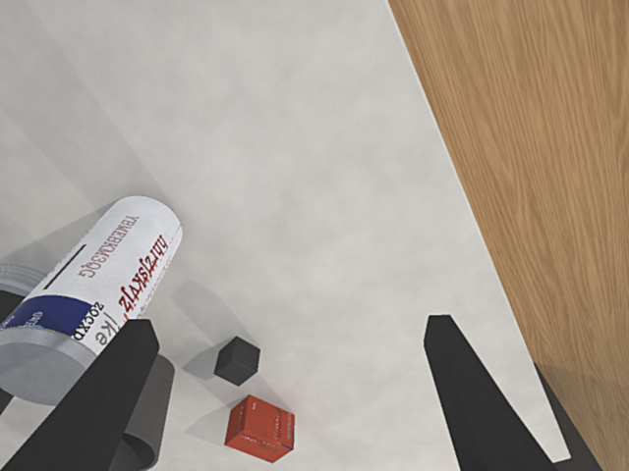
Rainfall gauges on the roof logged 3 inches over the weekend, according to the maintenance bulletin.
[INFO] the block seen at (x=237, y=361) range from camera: 12.8 inches
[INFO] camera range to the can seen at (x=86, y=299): 6.9 inches
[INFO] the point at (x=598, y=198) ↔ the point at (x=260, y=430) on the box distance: 52.1 inches
